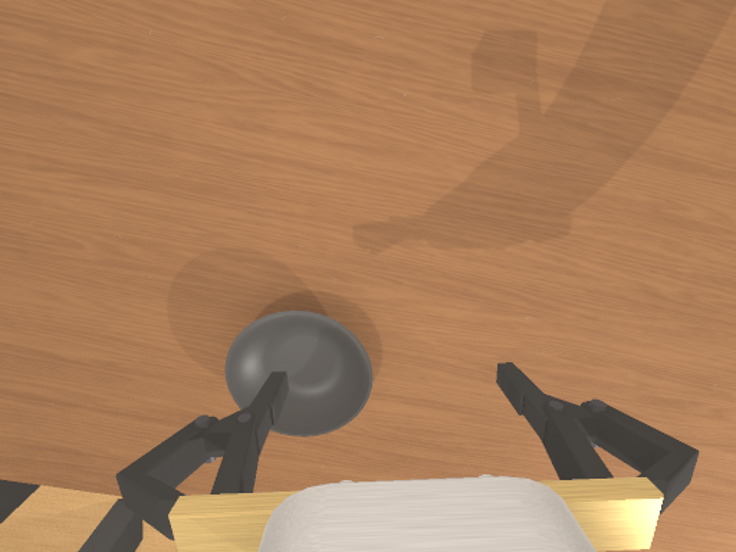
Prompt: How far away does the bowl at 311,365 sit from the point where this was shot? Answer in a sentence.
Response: Relative to the camera, the bowl at 311,365 sits at a depth of 315 mm.

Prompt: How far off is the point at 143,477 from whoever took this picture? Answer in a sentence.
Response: The distance between the lens and the point at 143,477 is 90 mm.

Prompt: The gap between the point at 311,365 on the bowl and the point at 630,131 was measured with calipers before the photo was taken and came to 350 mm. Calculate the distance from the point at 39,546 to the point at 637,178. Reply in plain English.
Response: Straight-line distance, the point at 39,546 to the point at 637,178: 2813 mm.

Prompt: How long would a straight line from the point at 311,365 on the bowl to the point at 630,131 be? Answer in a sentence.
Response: Taking depth into account, the point at 311,365 on the bowl and the point at 630,131 are 350 mm apart.

